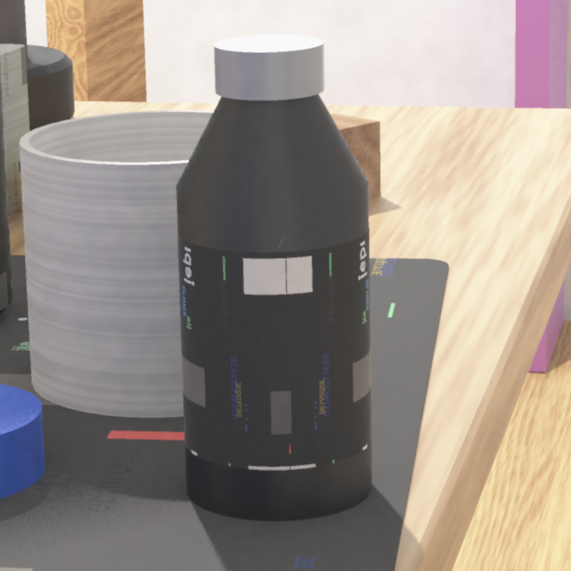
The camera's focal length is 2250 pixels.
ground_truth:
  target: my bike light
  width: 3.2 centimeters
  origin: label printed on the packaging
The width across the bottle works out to 5.2 centimeters.
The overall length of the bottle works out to 13.3 centimeters.
